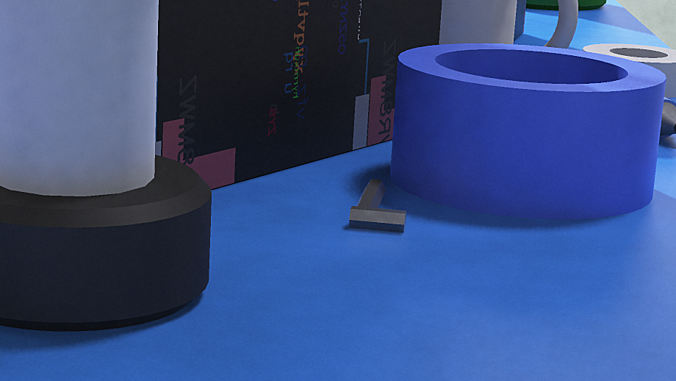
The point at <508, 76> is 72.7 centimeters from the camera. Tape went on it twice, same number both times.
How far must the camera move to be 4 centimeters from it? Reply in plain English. It works out to 68.7 centimeters.
